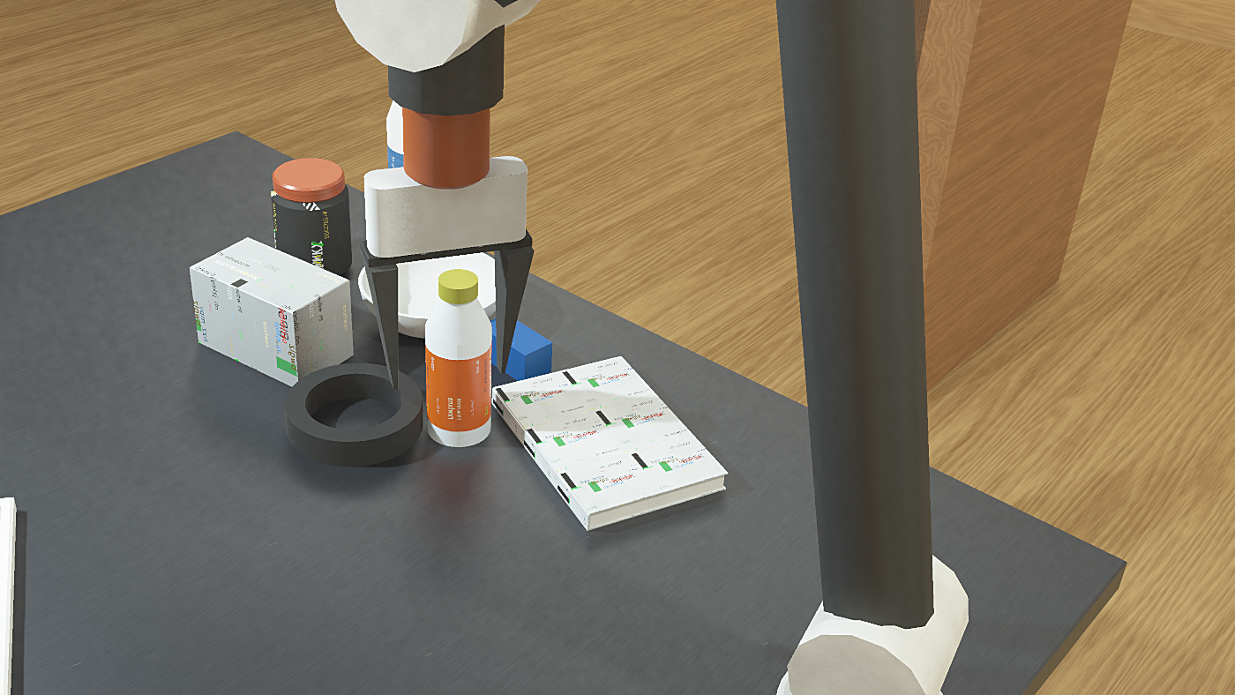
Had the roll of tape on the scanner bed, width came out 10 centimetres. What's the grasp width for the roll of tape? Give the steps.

Real size = 10.0 cm (given)
No estimate is needed, so the answer is 10.0 cm.
